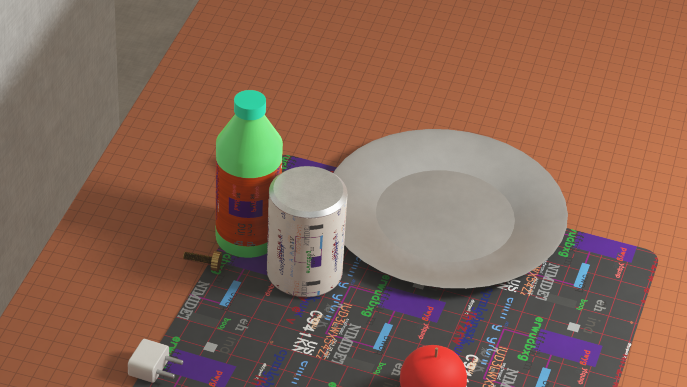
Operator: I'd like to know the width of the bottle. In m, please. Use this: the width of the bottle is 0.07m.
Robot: 0.07m.
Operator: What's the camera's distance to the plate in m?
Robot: 2.13m.
